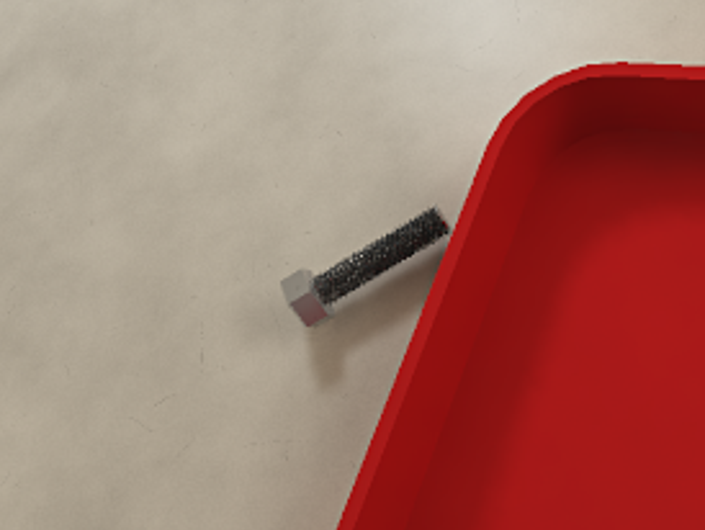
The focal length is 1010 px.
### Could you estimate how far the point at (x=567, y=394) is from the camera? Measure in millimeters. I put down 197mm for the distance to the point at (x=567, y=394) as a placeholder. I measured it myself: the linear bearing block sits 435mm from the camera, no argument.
Somewhere near 253mm.

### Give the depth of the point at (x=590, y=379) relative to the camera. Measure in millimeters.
I'd estimate 252mm.

